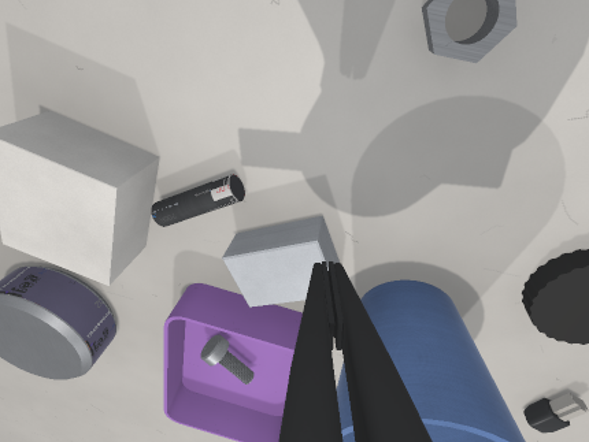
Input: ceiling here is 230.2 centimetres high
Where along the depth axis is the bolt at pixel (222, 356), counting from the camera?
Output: 22.8 centimetres.
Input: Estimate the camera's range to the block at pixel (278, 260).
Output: 16.6 centimetres.
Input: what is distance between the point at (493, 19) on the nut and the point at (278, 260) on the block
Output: 12.7 centimetres.
